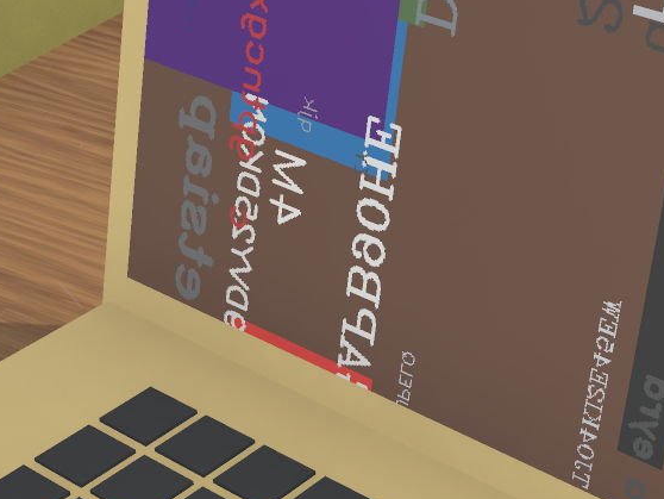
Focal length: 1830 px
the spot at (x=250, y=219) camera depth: 431 millimeters
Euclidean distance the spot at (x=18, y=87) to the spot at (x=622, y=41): 309 millimeters
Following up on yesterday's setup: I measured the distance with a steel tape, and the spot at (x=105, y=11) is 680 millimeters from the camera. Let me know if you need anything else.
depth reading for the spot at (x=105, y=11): 680 millimeters
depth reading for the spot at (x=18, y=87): 637 millimeters
